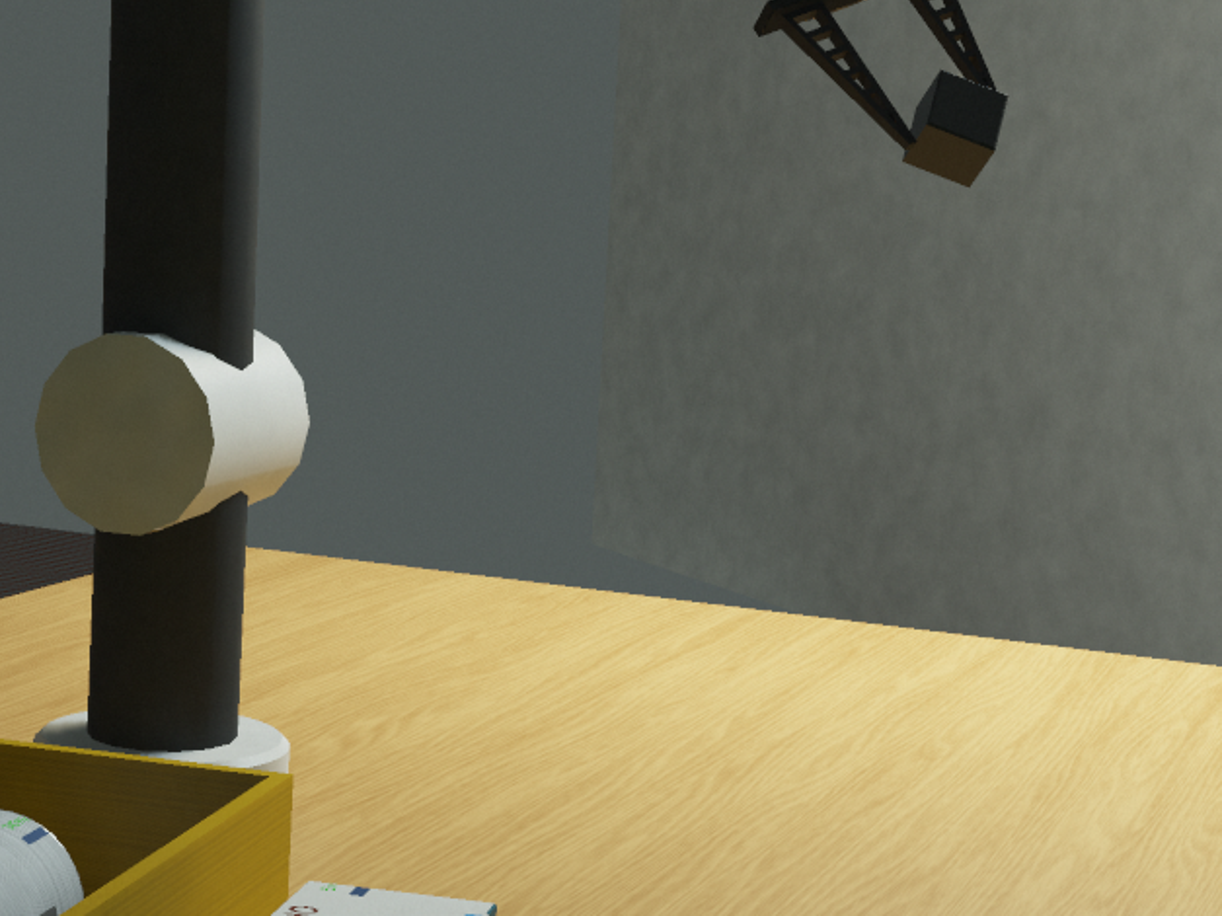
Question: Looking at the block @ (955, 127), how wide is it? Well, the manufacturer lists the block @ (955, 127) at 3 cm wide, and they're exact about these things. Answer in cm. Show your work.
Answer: True size = 3.0 cm, as given
So the width is 3.0 cm.
